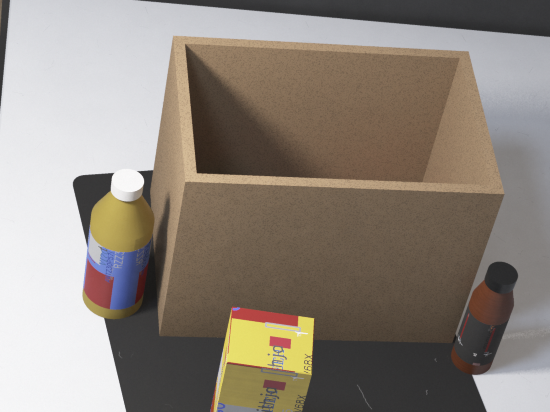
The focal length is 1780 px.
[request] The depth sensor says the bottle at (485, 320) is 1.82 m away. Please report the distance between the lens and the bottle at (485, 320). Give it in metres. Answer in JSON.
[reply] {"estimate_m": 1.82}
